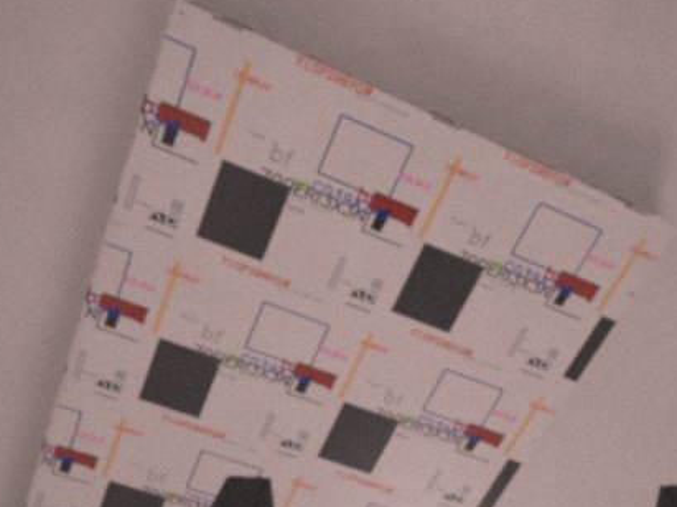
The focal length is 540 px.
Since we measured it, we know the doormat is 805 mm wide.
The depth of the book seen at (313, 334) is 170 mm.
